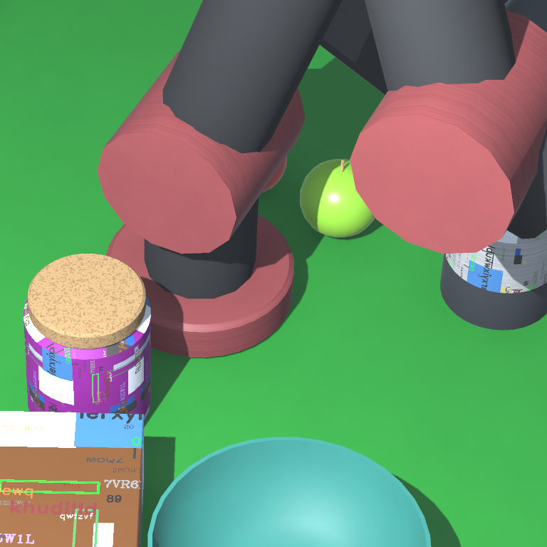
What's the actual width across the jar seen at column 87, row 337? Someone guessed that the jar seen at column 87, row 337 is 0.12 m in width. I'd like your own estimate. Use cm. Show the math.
Distance: about 165.2 cm
Opposite edges: (24, 337), (150, 337)
Apparent size = 150 - 24 = 126 px
Focal length: about 2380 px
Physical size = distance * apparent size / focal length = 165.2 * 126 / 2380 = 8.7 cm
